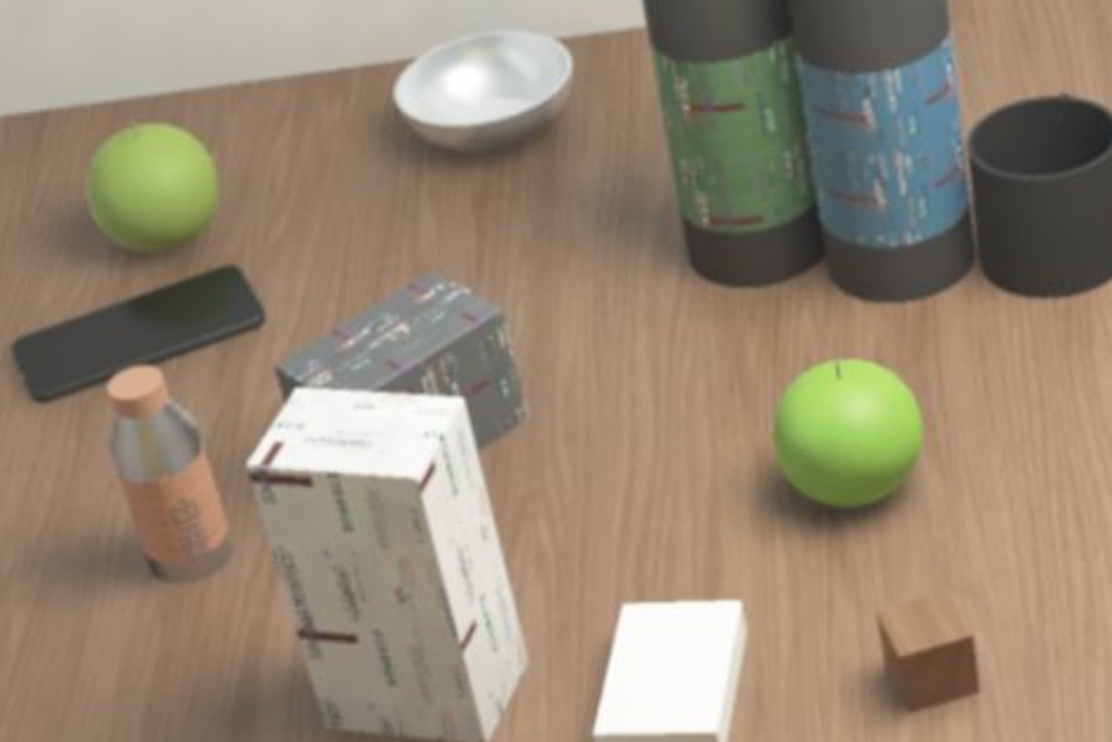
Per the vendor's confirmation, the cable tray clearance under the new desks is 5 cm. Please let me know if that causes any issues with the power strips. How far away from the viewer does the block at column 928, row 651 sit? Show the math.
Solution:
Actual size ≈ 4.4 cm
Opposite edges: (886, 664), (971, 639)
Size in pixels = √((971 - 886)² + (664 - 639)²) = 89 px
Focal length ≈ 3030 px
Depth = focal length × actual size / size in pixels = 3030 × 4.4 / 89 = 149.8 cm
